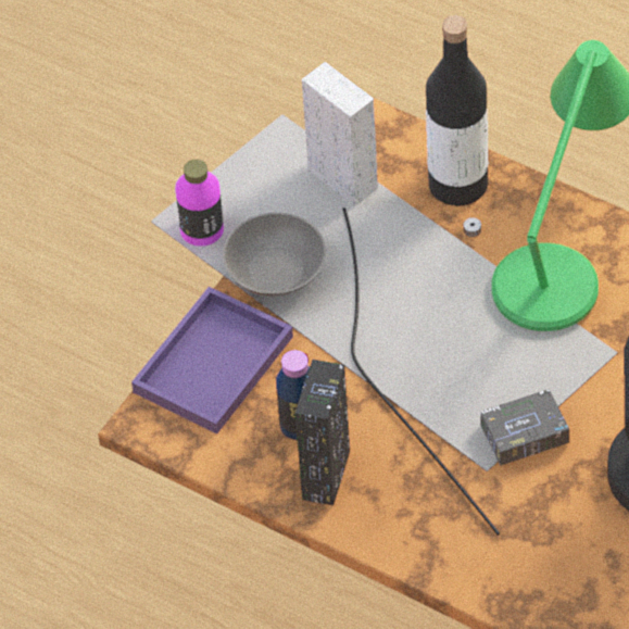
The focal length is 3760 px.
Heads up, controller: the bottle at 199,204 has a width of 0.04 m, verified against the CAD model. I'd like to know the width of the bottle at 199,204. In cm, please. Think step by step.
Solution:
Real size: about 4.0 cm, as given
Answer: 4.0 cm
